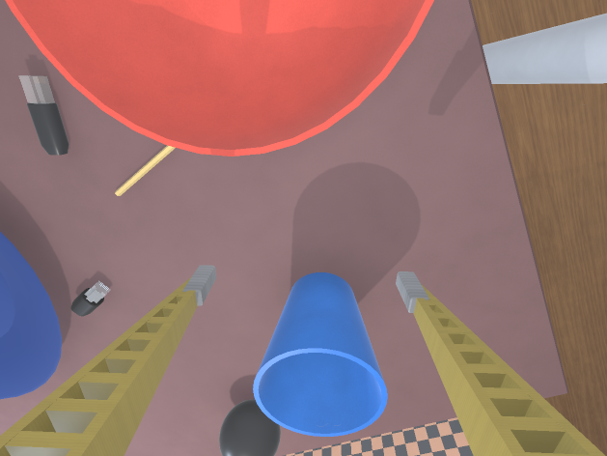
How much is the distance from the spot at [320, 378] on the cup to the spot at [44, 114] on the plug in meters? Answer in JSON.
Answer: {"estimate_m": 0.243}
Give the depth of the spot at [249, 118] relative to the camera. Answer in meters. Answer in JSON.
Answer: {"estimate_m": 0.153}
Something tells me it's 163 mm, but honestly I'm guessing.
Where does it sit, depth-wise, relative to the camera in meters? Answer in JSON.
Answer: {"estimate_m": 0.153}
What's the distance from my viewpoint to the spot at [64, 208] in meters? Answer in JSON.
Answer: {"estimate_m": 0.218}
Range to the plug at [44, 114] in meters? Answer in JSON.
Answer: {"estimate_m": 0.178}
